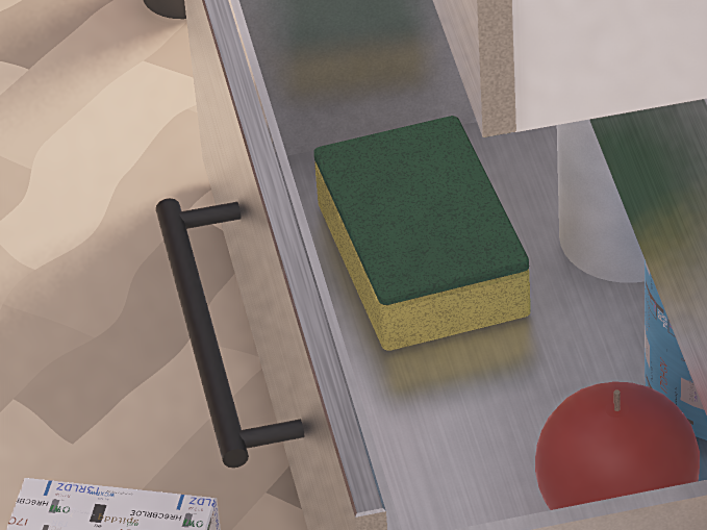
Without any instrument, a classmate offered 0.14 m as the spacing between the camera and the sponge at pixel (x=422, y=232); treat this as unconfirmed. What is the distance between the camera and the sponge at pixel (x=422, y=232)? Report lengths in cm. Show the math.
Physical span ≈ 7.6 cm
Edges: (345, 266), (497, 197)
Span in the image = sqrt((497 - 345)^2 + (266 - 197)^2) = 167 px
Focal length ≈ 3750 px
Depth = focal length * physical span / span in the image = 3750 * 7.6 / 167 = 170.7 cm
